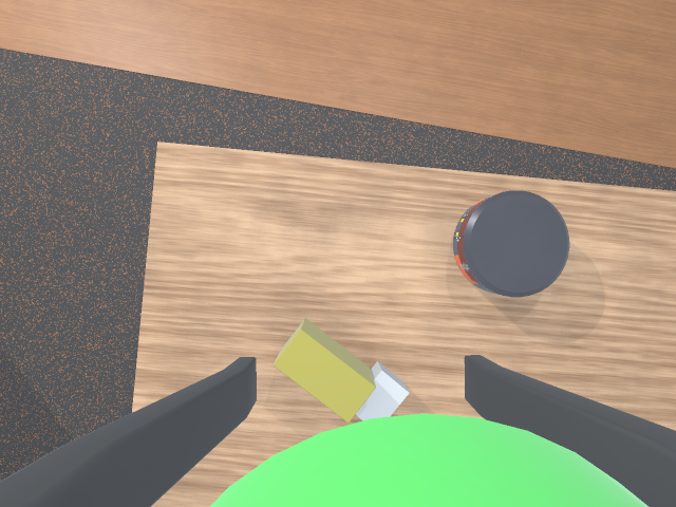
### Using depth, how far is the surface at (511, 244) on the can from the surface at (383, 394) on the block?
6.1in

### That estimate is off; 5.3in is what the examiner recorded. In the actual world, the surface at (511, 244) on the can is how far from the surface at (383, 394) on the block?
5.3in

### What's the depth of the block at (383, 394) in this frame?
10.6in

